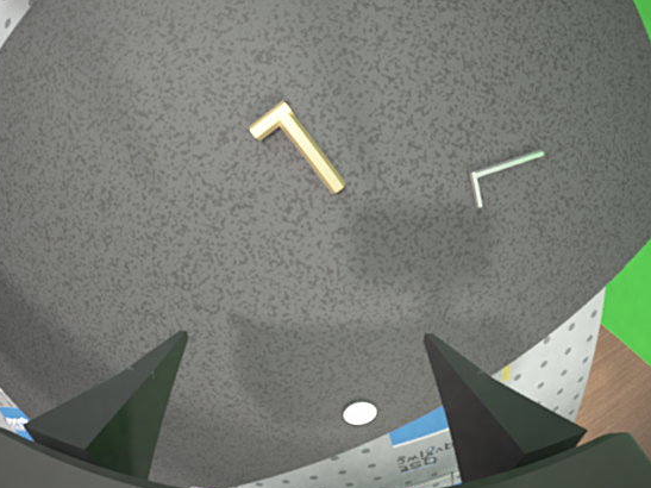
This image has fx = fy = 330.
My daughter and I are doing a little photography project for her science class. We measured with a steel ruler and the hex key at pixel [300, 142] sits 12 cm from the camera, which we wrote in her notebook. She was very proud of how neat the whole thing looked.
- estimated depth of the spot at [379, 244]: 14 cm.
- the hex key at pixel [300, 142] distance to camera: 12 cm.
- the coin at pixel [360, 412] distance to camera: 17 cm.
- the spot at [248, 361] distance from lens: 16 cm.
